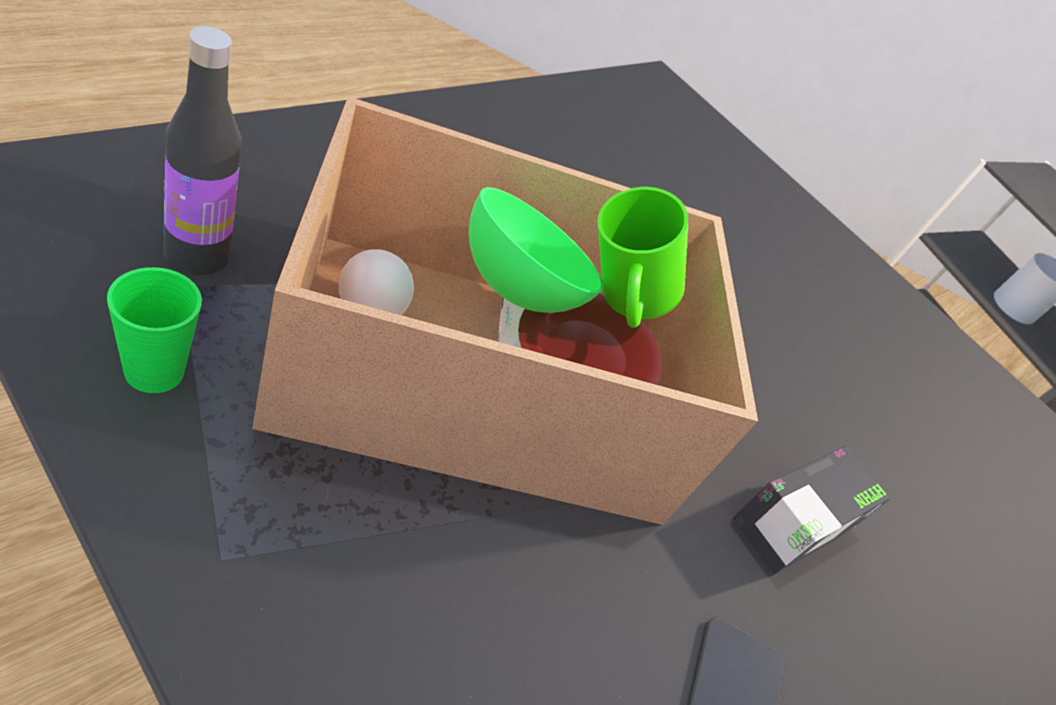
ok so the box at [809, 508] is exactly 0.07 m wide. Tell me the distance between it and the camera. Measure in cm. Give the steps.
Physical size = 7.0 cm (from the question)
Edges: (786, 474), (833, 539)
Size in pixels = √((833 - 786)² + (539 - 474)²) = 80 px
Focal length ≈ 820 px
Distance = focal length × physical size / size in pixels = 820 × 7.0 / 80 = 71.8 cm
